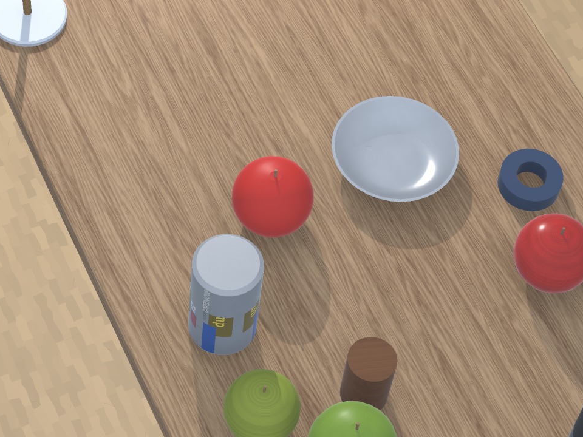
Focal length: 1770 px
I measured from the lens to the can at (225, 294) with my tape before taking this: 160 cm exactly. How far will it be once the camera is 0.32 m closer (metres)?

Going by the figure you gave, it's 1.28 m.

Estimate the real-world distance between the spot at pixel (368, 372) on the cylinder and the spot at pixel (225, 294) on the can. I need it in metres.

0.15 m

